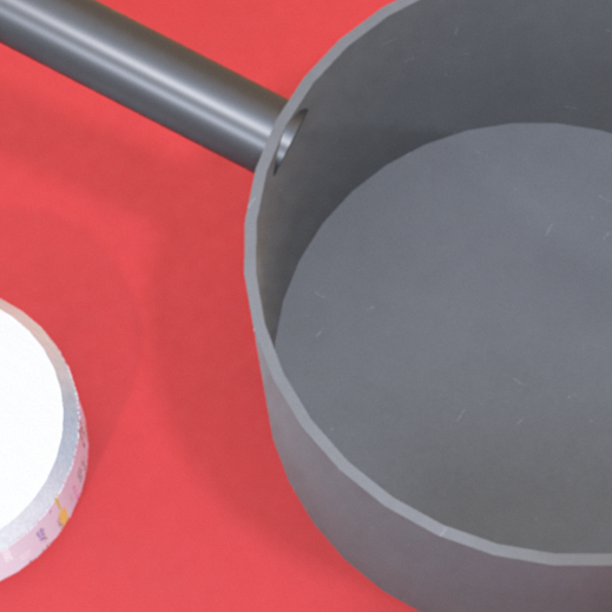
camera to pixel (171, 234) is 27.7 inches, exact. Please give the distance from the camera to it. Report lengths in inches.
27.7 inches.
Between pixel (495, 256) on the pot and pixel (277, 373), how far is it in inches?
Around 5.2 inches.
